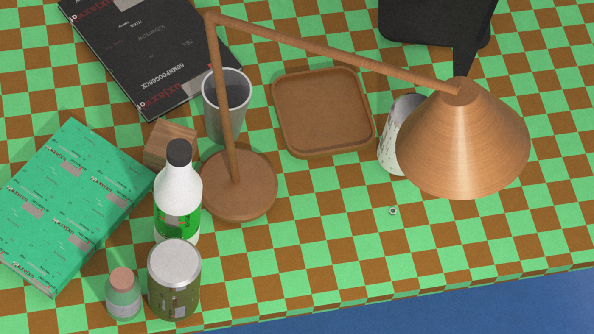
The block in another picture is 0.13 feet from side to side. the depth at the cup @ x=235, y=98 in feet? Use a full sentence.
The camera is separated from the cup @ x=235, y=98 by 5.4 feet.
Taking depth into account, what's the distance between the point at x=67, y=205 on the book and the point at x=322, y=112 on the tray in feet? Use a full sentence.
A straight line from the point at x=67, y=205 on the book to the point at x=322, y=112 on the tray would be 1.3 feet long.
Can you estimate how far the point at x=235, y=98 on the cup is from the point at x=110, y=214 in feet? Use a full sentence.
In the real scene, the point at x=235, y=98 on the cup and the point at x=110, y=214 are separated by 0.8 feet, point to point.
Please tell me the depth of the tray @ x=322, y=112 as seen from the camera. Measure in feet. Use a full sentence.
The z-distance from the camera to the tray @ x=322, y=112 is 5.6 feet.
